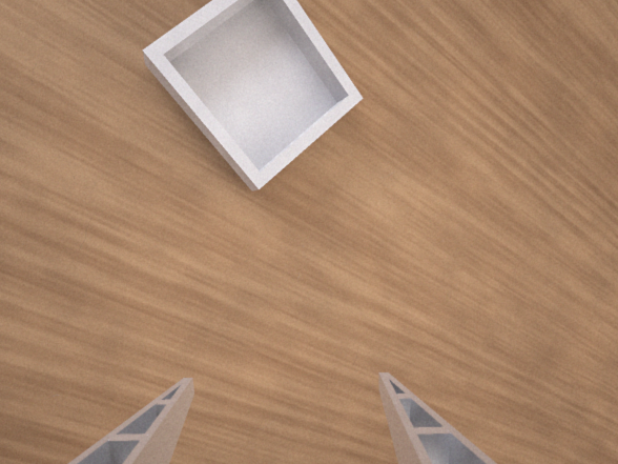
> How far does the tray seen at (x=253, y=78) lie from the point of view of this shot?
The z-distance from the camera to the tray seen at (x=253, y=78) is 23.3 cm.
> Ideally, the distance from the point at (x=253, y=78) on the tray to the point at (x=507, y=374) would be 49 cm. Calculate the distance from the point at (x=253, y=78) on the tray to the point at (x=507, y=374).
The 3D distance between the point at (x=253, y=78) on the tray and the point at (x=507, y=374) comes to 32.7 cm.
